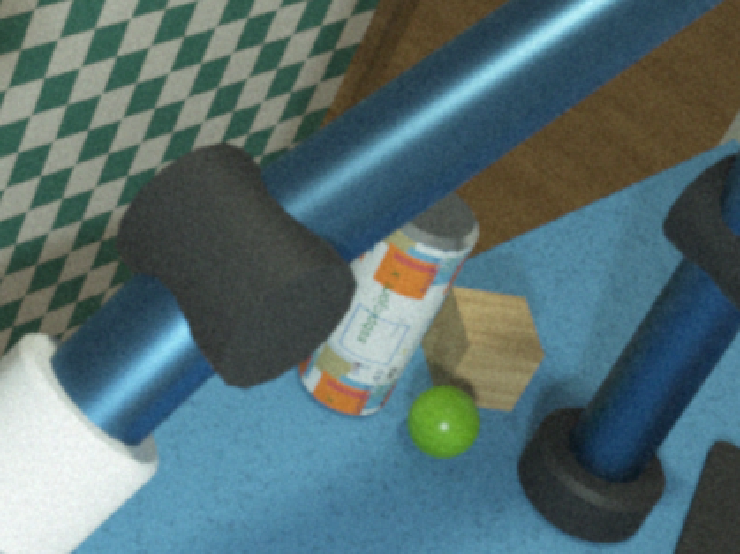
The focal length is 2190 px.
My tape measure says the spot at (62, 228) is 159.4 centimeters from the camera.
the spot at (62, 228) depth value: 159.4 centimeters
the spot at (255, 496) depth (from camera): 109.7 centimeters
